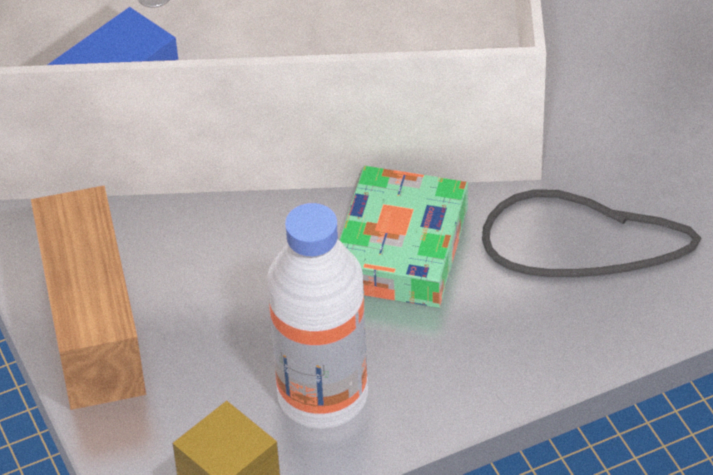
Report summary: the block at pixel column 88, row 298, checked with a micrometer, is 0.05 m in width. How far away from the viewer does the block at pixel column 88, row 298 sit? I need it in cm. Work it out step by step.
True span ~ 5.0 cm (as stated)
Endpoints: (50, 304), (126, 289)
Apparent span = sqrt((126 - 50)**2 + (304 - 289)**2) = 77 px
Focal length ~ 2410 px
Distance from the camera = focal length * true span / apparent span = 2410 * 5.0 / 77 = 156.5 cm
